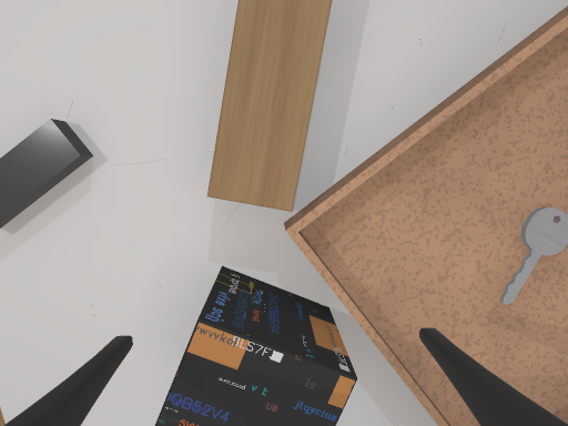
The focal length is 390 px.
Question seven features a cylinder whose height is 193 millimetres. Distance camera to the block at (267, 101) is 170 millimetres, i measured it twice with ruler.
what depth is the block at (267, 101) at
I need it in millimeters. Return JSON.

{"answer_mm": 170}

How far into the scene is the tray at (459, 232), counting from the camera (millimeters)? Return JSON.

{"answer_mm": 206}

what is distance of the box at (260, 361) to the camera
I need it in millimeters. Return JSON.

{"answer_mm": 139}

